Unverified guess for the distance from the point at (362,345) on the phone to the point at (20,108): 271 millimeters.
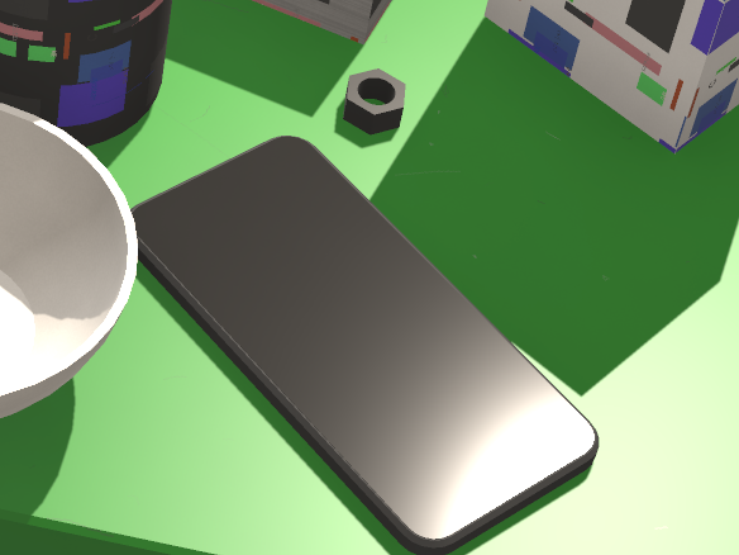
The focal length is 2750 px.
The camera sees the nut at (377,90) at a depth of 931 millimeters.
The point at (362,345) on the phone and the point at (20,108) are 134 millimeters apart.
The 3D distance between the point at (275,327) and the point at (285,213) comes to 48 millimeters.
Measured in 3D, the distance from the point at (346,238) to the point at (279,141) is 46 millimeters.
